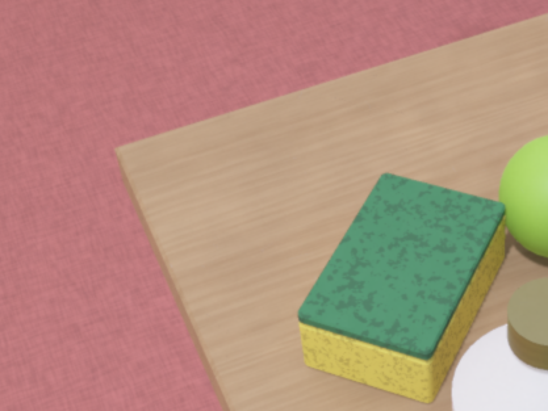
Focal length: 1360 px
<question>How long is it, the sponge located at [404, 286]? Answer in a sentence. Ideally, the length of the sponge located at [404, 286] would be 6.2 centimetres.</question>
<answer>It comes to about 10.2 centimetres.</answer>
